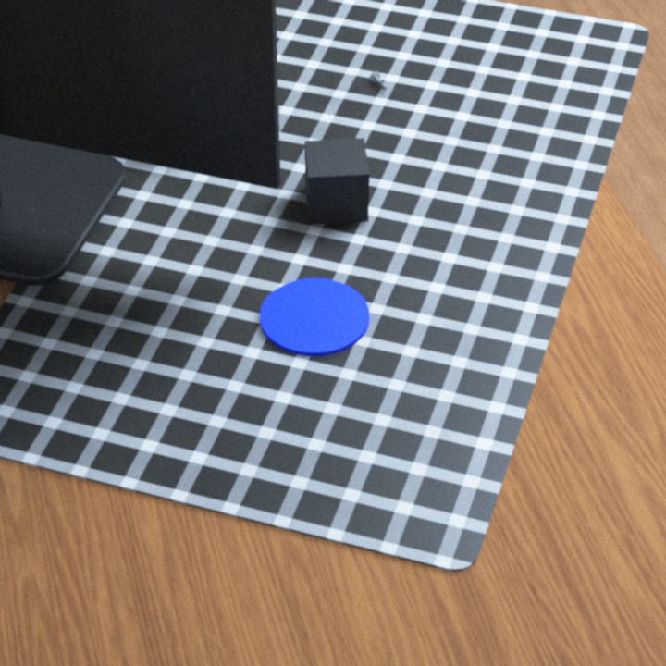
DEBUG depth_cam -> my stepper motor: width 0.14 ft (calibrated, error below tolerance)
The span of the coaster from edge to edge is 0.3 ft.
